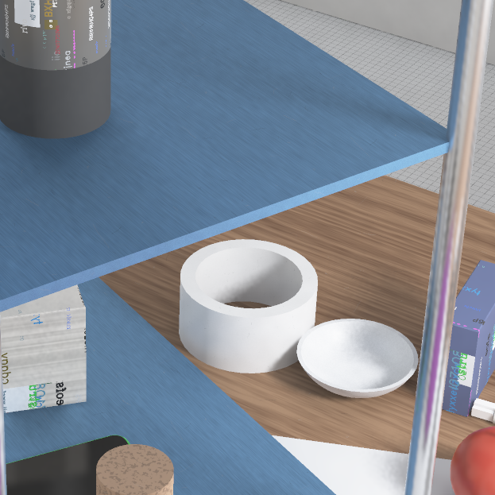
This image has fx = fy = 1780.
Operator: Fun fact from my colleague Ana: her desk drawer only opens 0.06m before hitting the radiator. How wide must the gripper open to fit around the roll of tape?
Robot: 0.1m
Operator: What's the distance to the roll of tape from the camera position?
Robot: 1.31m
